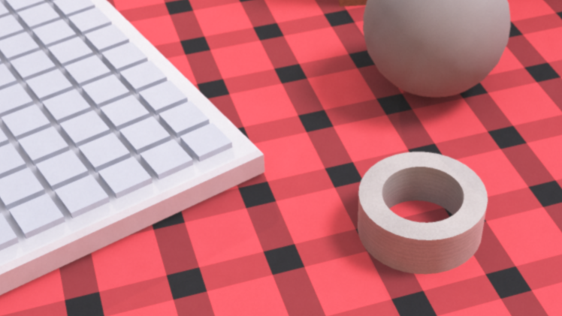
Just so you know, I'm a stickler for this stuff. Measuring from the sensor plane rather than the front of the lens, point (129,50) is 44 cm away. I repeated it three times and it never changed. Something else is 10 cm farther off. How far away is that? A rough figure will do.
54 cm

